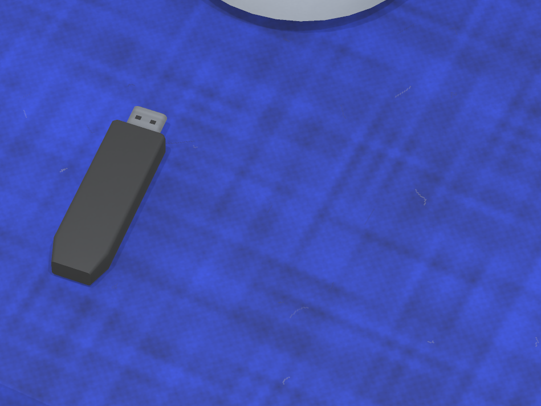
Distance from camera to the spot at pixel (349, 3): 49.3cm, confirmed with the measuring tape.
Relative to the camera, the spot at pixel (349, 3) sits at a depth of 49.3cm.
